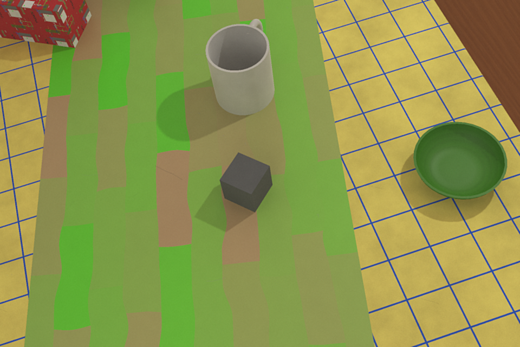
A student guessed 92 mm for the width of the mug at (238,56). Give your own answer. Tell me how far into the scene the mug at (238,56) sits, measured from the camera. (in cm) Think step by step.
Actual span ≈ 7.9 cm
Edges: (211, 76), (271, 62)
Span in the image = √((271 − 211)² + (76 − 62)²) = 62 px
Focal length ≈ 700 px
Distance from the camera = focal length × actual span ÷ span in the image = 700 × 7.9 ÷ 62 = 89.2 cm
